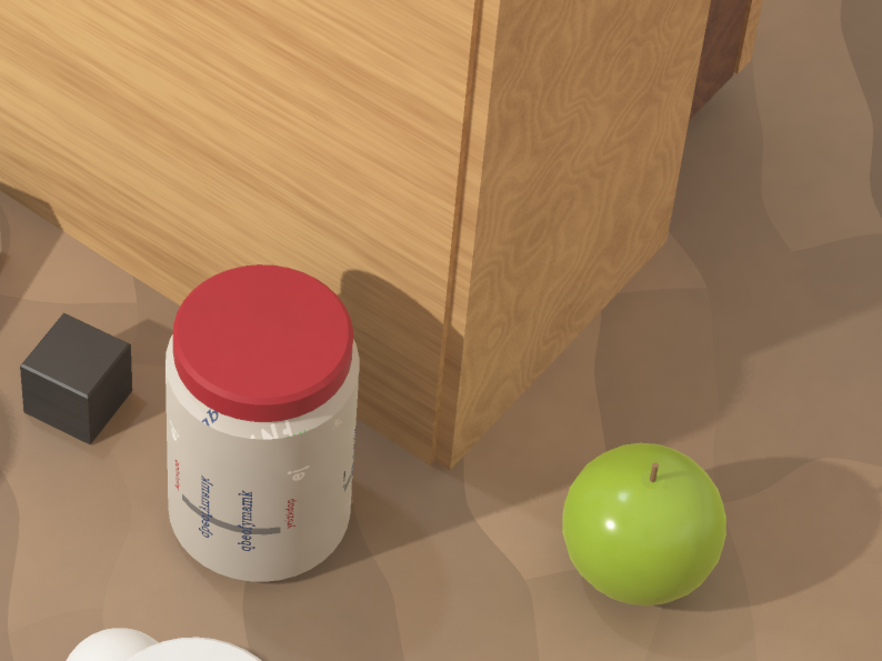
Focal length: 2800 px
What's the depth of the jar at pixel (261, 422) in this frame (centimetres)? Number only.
109.9
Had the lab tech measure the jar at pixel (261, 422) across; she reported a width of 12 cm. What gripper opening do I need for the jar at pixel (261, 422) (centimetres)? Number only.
12
